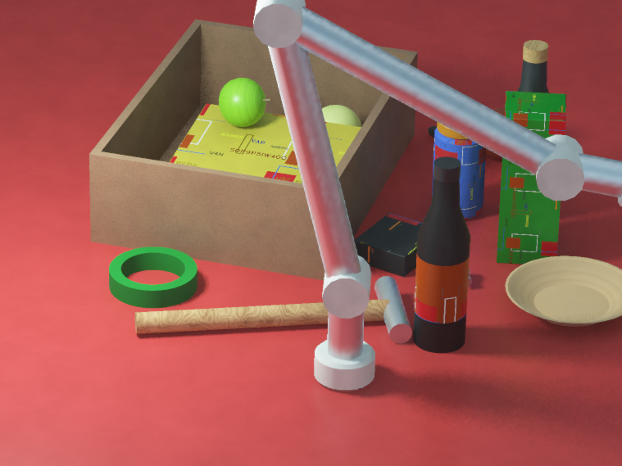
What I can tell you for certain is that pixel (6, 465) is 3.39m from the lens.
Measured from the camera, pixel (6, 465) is 3.39m away.
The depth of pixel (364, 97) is 4.08m.
